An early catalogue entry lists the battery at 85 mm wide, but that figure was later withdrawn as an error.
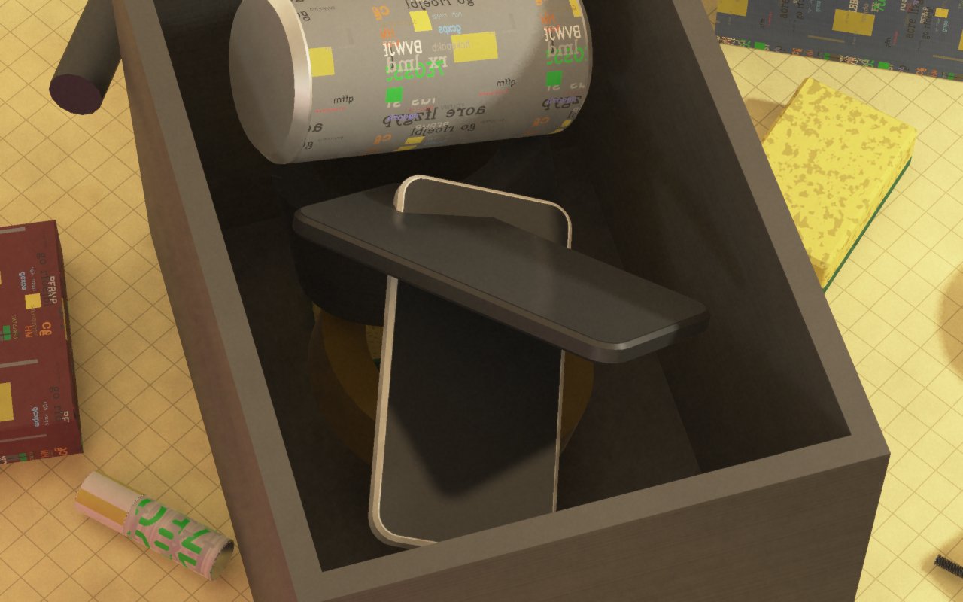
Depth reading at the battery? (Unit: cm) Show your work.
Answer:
True span ≈ 1.8 cm
Edges: (143, 544), (164, 504)
Span in pixels = √((164 - 143)² + (544 - 504)²) = 45 px
Focal length ≈ 2980 px
Depth = focal length × true span / span in pixels = 2980 × 1.8 / 45 = 119.2 cm
